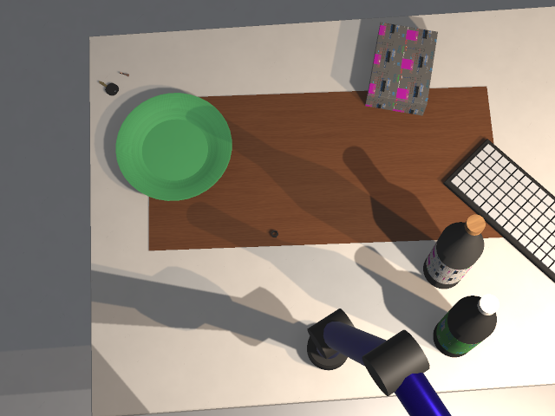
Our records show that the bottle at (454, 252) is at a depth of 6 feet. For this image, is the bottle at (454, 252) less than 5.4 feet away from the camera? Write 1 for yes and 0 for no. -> 0
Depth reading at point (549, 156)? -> 7.1 feet.
